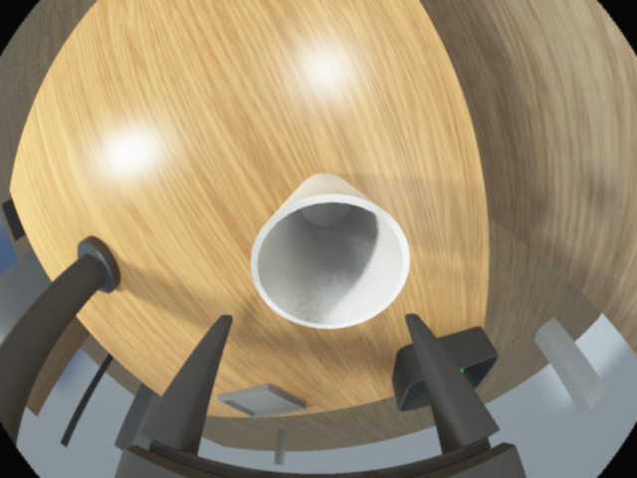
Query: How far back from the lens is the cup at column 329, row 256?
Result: 6.4 in from the camera.
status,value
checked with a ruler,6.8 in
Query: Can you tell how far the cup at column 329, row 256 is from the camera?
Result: You said it's 6.8 in.
